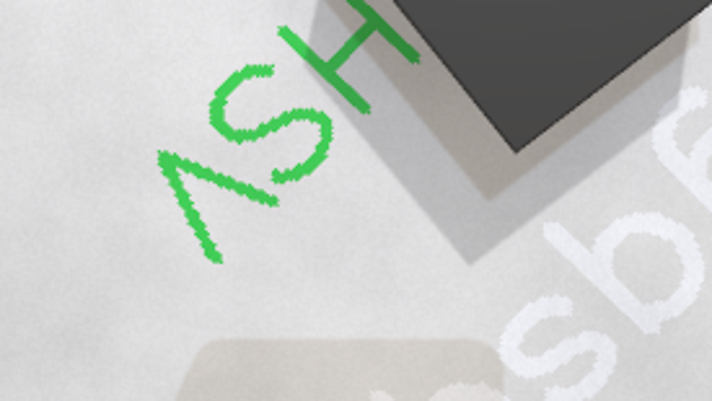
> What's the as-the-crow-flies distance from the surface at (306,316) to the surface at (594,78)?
The distance is about 8.5 cm.
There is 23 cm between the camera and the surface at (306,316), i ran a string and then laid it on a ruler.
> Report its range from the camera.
I'll go with the given 23 cm.
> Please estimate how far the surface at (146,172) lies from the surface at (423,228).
It comes to 4.8 cm.
